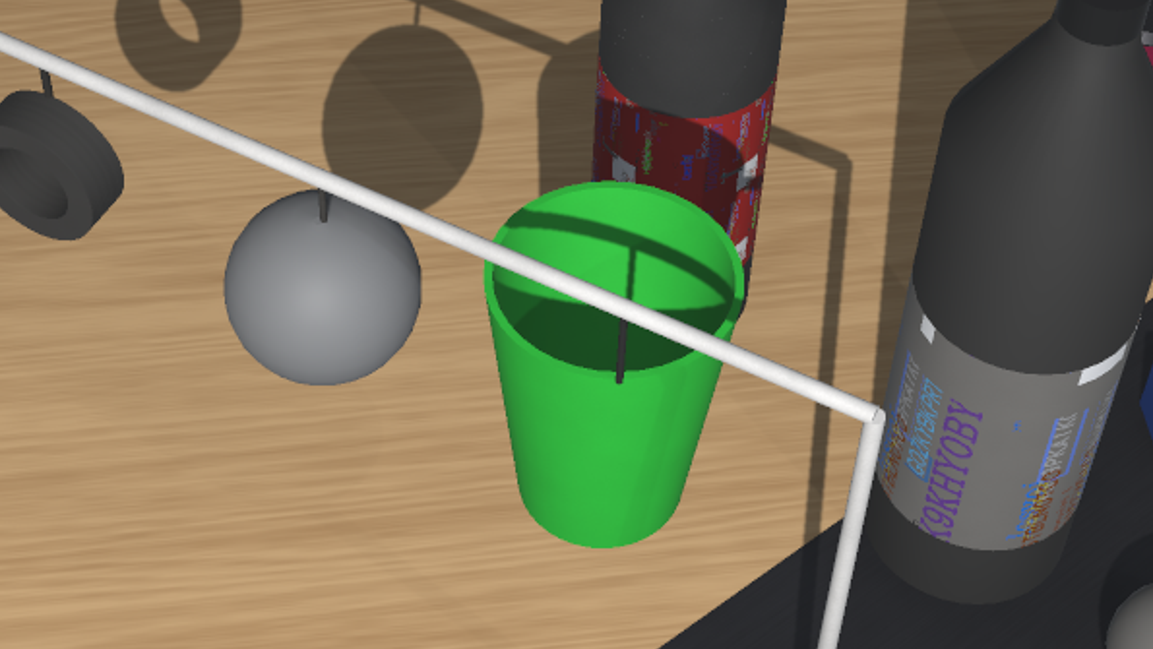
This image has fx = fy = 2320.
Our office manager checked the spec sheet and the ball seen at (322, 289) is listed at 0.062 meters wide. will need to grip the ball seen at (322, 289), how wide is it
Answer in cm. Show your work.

Real size = 6.2 cm (from the question)
So the width is 6.2 cm.
